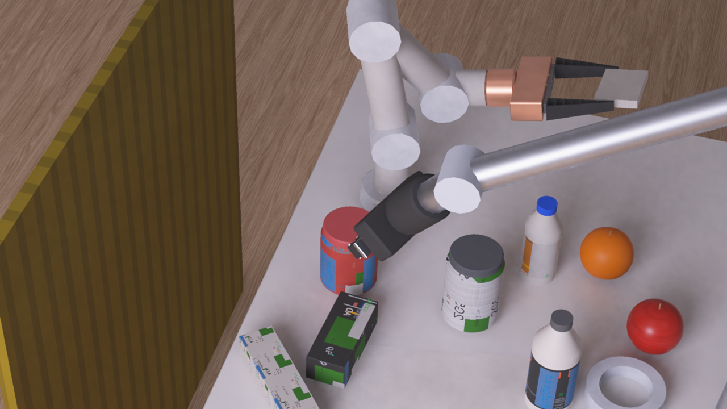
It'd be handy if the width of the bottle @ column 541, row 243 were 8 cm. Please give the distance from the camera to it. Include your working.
True size ≈ 5.4 cm
Opposite edges: (523, 237), (560, 243)
Apparent size = √((560 - 523)² + (243 - 237)²) = 37 px
Focal length ≈ 1570 px
Distance = focal length × true size / apparent size = 1570 × 5.4 / 37 = 229.1 cm
